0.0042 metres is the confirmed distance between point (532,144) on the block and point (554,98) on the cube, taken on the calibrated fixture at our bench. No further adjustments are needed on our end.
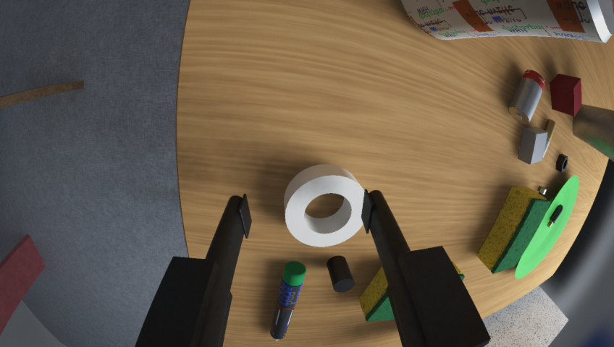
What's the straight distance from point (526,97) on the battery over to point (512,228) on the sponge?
About 0.148 metres
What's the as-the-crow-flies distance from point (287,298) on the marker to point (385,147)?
About 0.15 metres
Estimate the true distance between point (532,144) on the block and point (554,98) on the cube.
It looks closer to 0.094 metres, so I'd double-check that 0.0042 metres.
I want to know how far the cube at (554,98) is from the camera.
About 0.153 metres
